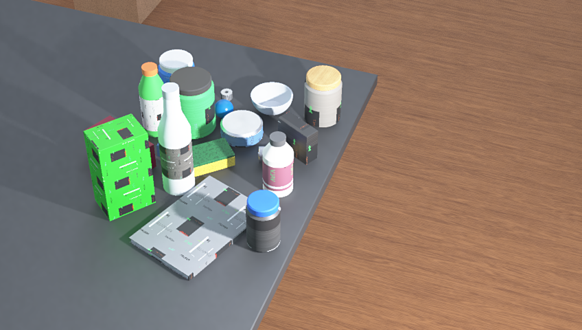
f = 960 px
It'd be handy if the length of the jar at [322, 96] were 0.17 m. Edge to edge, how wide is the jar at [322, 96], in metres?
0.07 m

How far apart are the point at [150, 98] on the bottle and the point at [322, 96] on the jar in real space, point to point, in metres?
0.34 m

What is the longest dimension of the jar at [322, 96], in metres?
0.12 m

